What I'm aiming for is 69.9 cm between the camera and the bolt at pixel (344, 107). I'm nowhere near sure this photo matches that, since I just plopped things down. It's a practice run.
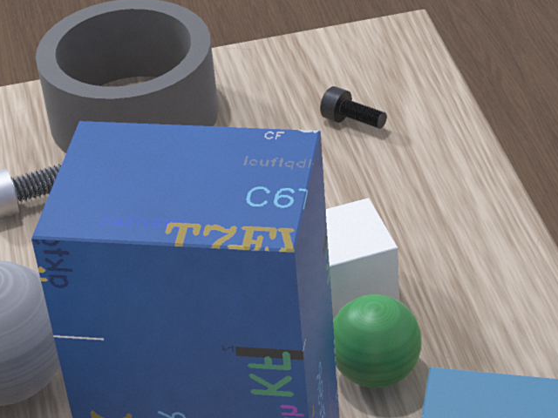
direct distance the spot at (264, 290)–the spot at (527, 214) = 28.9 cm
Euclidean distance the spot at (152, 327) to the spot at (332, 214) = 20.1 cm
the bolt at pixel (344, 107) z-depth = 86 cm
